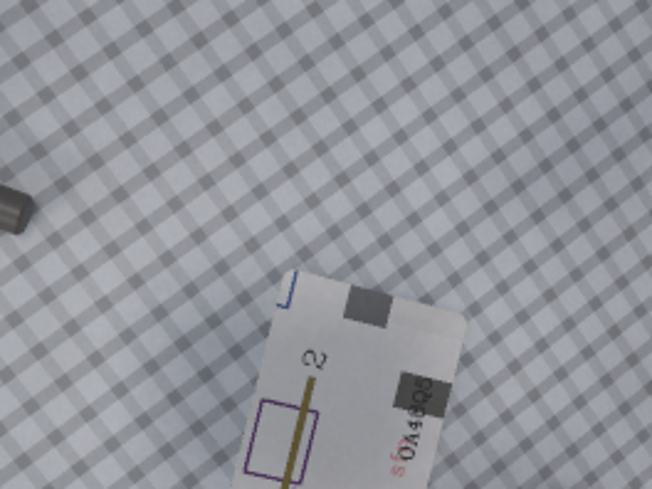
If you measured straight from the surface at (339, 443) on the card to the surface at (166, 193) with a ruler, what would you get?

8.2 centimeters

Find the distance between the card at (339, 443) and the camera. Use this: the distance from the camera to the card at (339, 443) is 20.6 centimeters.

20.6 centimeters

